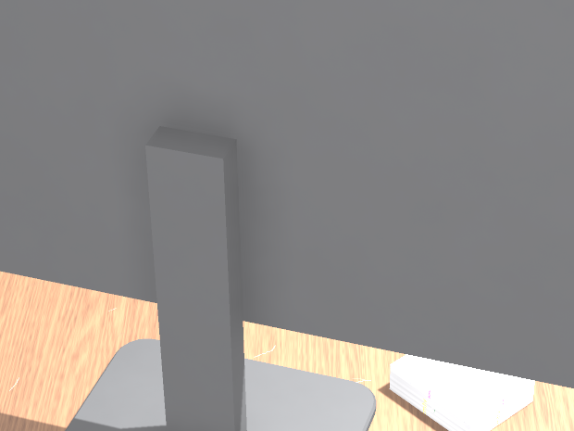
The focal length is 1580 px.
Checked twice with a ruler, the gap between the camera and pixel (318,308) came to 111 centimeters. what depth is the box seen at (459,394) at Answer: 121.7 centimeters
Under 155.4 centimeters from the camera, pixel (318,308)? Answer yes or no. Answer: yes
